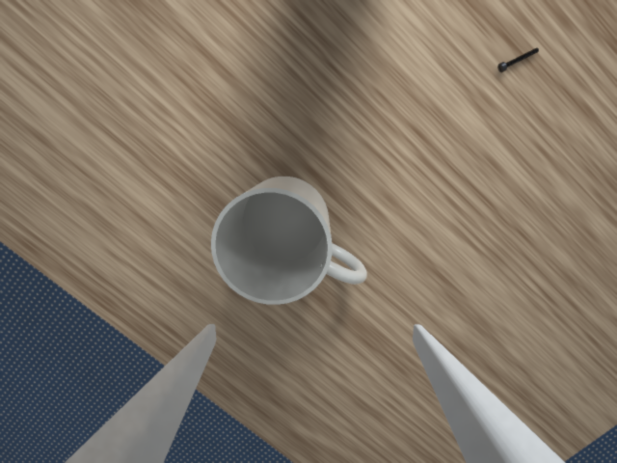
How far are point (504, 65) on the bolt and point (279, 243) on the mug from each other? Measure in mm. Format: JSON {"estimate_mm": 239}
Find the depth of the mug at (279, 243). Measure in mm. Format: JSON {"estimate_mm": 319}
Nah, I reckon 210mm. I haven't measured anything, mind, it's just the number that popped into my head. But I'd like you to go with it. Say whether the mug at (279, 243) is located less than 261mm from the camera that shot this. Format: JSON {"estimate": false}
